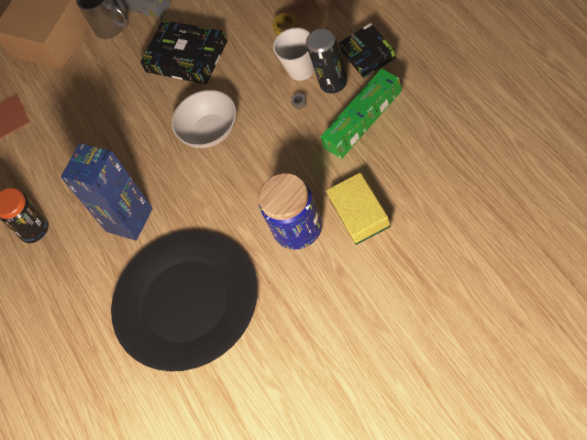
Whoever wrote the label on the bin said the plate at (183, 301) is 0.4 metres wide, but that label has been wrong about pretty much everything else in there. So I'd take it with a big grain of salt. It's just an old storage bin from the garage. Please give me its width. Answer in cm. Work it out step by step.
Depth ≈ 169.5 cm
Opposite edges: (130, 355), (238, 247)
Apparent span = √((238 - 130)² + (355 - 247)²) = 153 px
Focal length ≈ 990 px
Actual span = depth · apparent span / focal length = 169.5 · 153 / 990 = 26.2 cm
